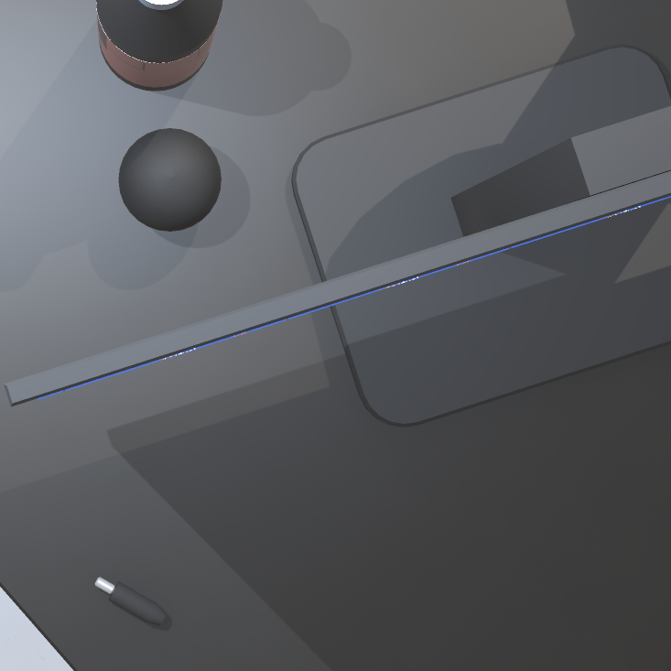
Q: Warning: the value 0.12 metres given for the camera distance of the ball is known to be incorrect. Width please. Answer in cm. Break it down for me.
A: Distance ≈ 97.6 cm
Edge pixels: (133, 216), (205, 144)
Size in the image = sqrt((205 - 133)^2 + (216 - 144)^2) = 102 px
Focal length ≈ 1800 px
True size = distance * size in the image / focal length = 97.6 * 102 / 1800 = 5.5 cm
